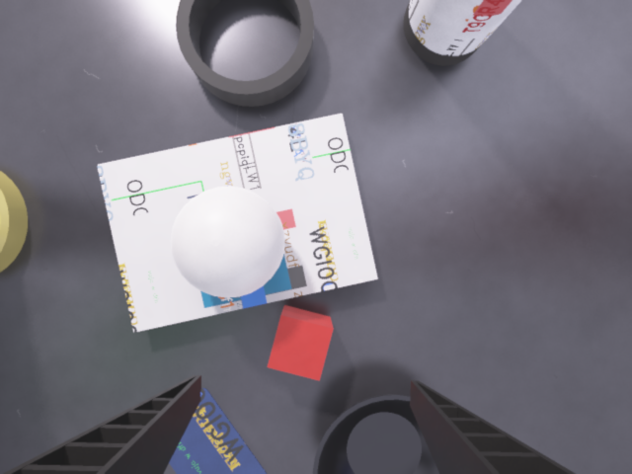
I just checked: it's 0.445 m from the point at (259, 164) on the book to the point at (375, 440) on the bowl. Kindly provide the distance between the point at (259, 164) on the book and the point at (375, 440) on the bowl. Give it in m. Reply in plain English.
It's 0.445 m, as stated.

